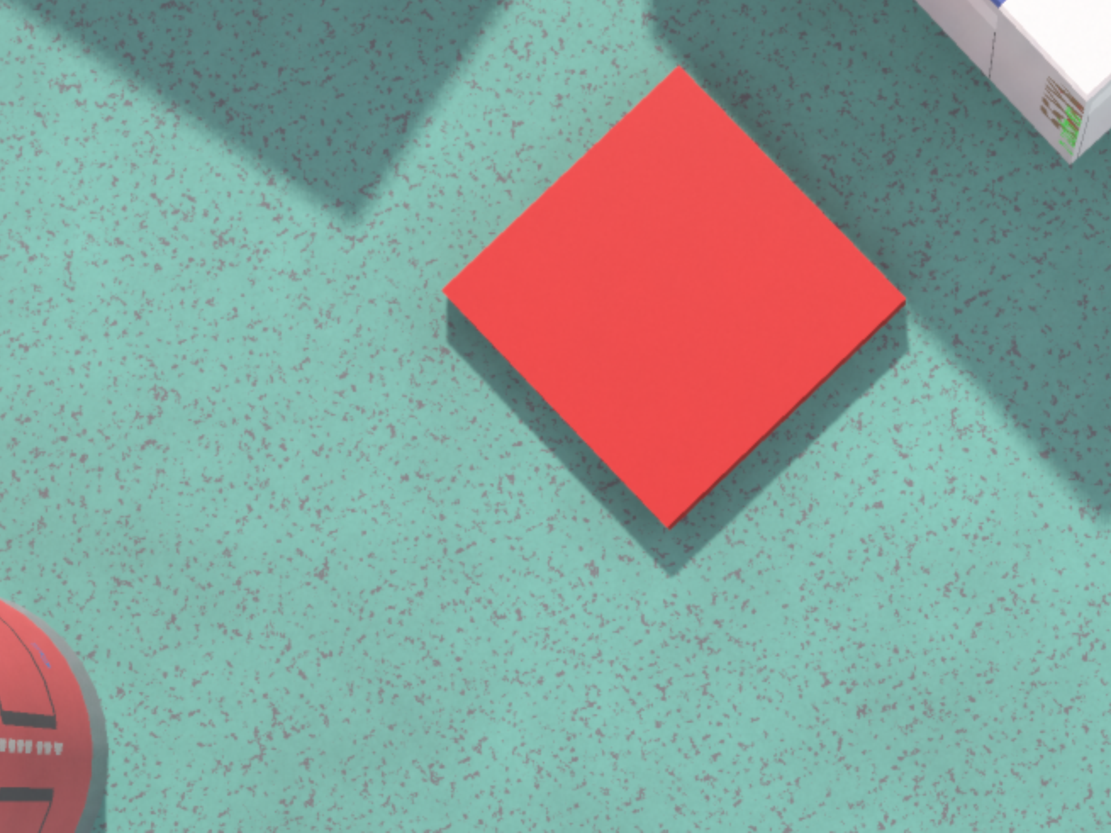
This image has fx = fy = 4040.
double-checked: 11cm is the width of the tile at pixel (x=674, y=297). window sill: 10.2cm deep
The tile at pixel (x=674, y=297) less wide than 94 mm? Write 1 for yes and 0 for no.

0

